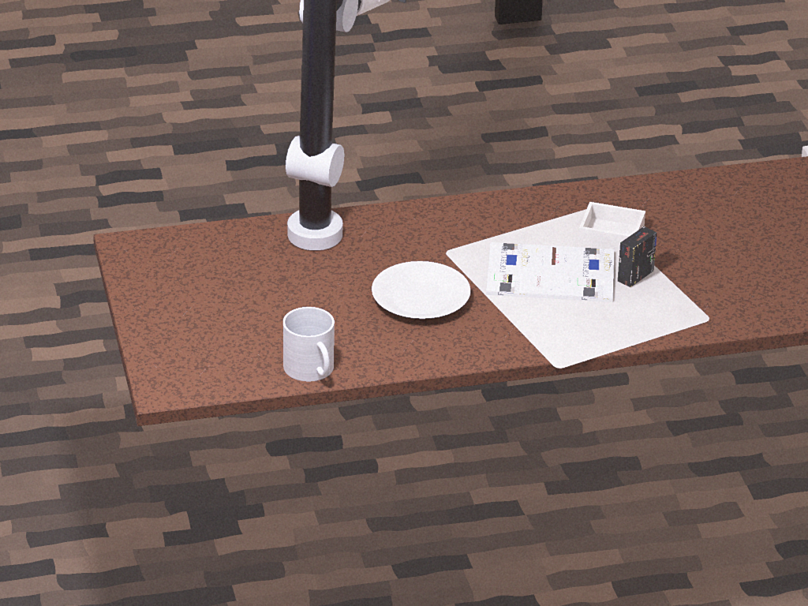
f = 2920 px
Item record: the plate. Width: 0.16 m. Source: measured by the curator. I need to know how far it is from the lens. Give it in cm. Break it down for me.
Physical size = 16.0 cm (as stated)
Edge pixels: (372, 289), (469, 289)
Apparent size = 469 - 372 = 97 px
Depth = focal length × physical size / apparent size = 2920 × 16.0 / 97 = 481.6 cm
